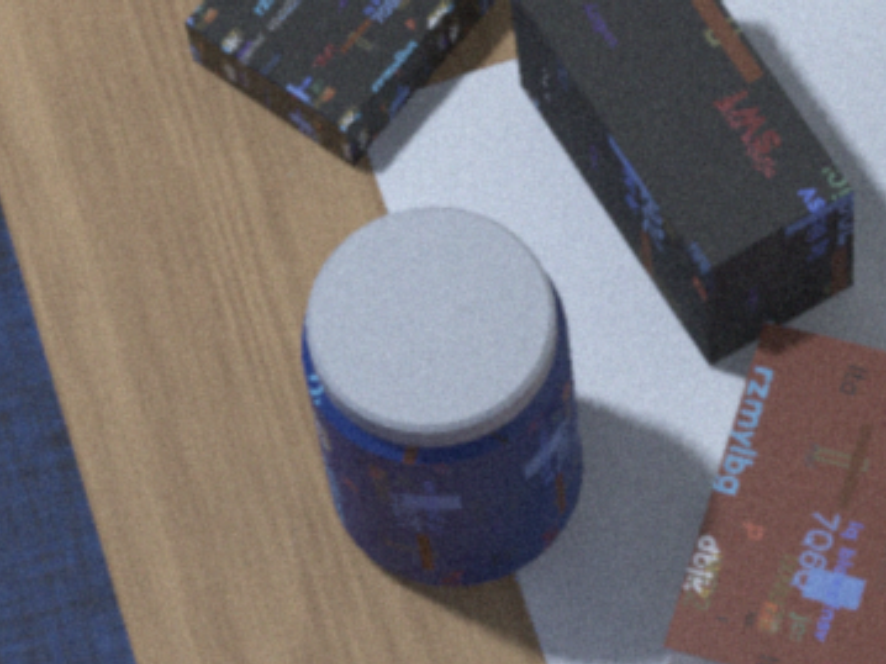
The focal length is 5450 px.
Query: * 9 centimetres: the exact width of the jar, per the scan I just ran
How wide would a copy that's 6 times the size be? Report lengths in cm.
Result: 54 centimetres
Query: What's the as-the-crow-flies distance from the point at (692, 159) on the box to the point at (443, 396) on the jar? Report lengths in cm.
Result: ~15 centimetres
